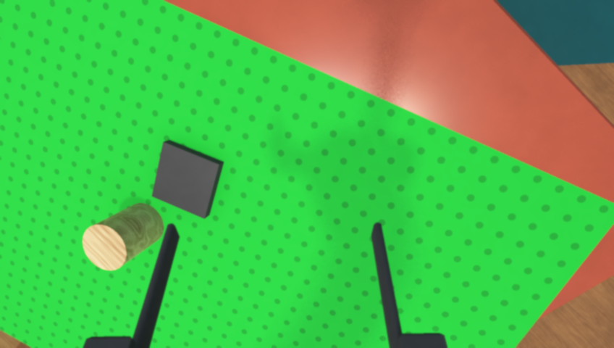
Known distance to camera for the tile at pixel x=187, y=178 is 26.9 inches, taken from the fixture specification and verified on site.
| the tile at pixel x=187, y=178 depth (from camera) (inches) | 26.9 |
